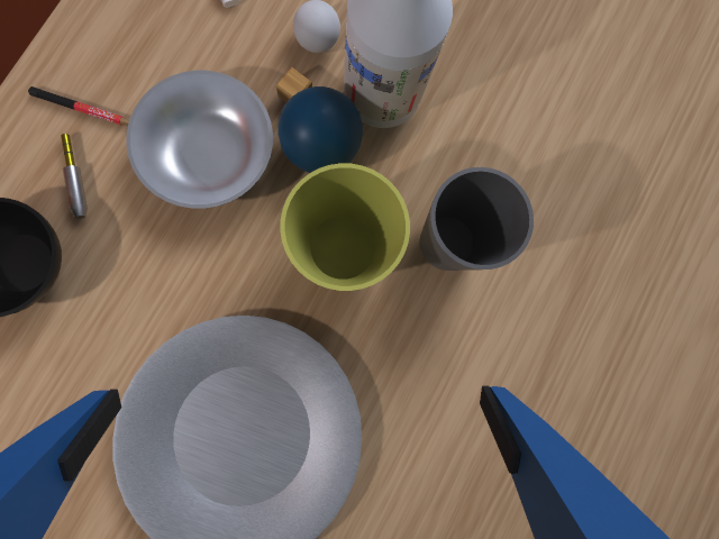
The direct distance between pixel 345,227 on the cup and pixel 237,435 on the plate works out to 19 centimetres.
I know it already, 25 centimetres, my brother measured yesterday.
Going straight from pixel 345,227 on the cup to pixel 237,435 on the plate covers 25 centimetres.
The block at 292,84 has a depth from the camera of 51 centimetres.
